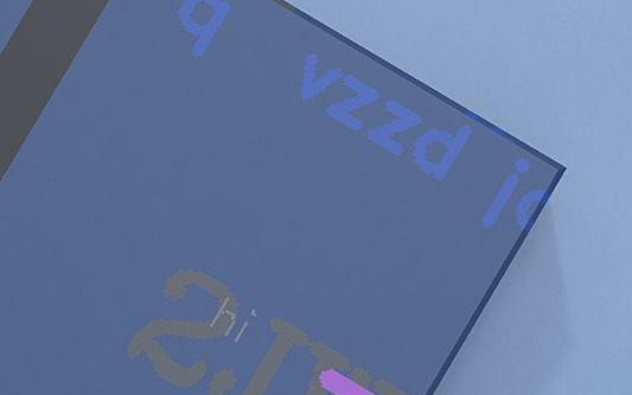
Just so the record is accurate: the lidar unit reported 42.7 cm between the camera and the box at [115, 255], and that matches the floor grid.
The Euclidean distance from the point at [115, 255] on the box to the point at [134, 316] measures 0.8 cm.
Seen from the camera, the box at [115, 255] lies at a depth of 42.7 cm.
